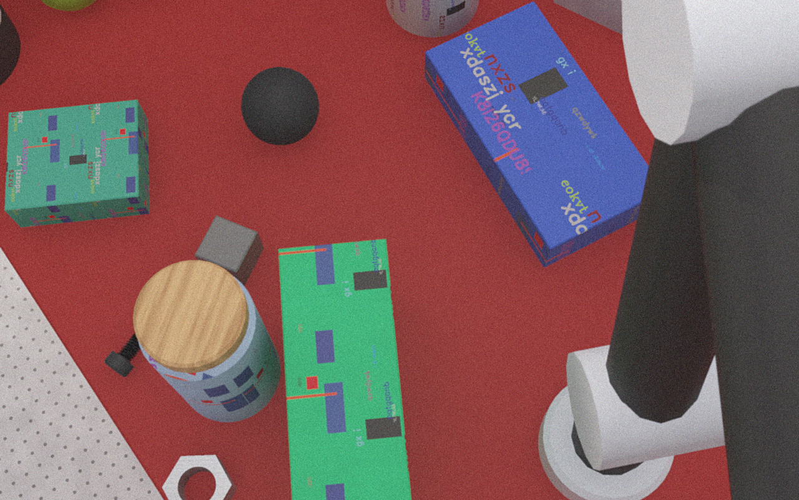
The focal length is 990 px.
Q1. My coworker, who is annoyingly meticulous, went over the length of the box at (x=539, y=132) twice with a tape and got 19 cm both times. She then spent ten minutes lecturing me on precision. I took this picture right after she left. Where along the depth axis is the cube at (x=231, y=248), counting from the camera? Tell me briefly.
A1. That's 71.7 cm.

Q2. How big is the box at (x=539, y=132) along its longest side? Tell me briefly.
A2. It's 19 cm.

